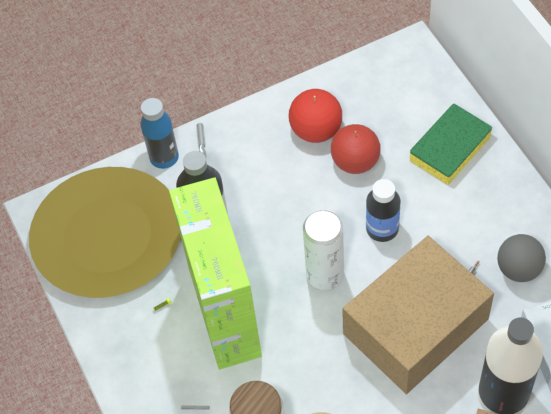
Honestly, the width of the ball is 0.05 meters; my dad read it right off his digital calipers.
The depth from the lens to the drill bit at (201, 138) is 1.34 meters.
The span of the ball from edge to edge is 0.05 meters.
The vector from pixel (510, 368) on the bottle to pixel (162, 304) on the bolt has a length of 0.38 meters.
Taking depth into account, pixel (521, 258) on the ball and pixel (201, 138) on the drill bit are 0.39 meters apart.
